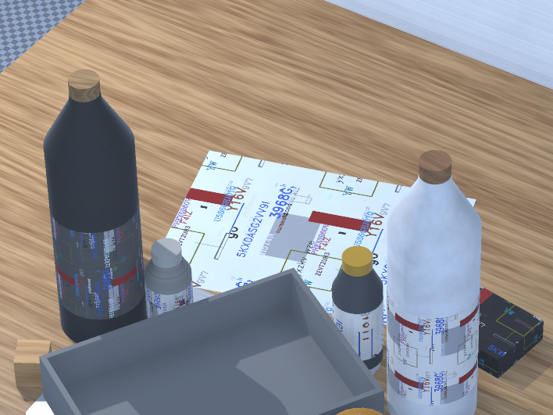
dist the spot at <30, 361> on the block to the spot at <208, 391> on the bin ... 18 centimetres
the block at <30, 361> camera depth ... 291 centimetres
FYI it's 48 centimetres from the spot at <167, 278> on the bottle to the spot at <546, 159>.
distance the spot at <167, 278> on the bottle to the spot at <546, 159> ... 48 centimetres
